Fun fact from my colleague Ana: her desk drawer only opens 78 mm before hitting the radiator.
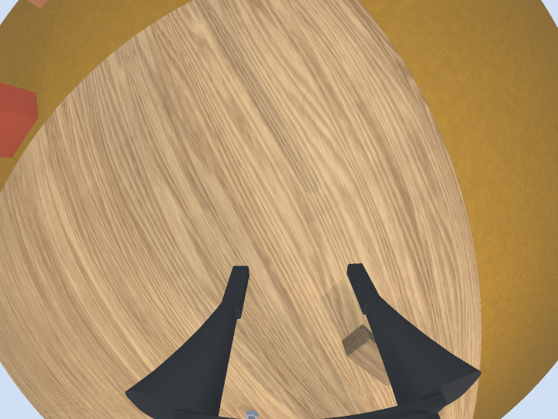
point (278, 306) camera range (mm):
177
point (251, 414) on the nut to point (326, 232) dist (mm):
216
